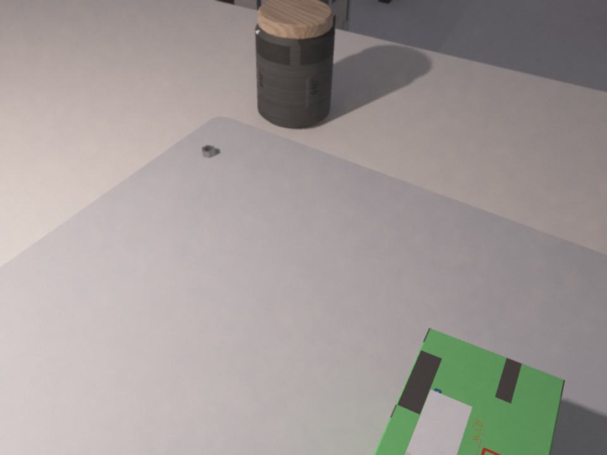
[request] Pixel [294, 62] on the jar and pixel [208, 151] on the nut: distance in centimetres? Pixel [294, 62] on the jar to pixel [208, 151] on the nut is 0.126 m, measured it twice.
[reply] 12.6
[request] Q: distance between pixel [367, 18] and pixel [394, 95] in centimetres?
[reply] 228.6
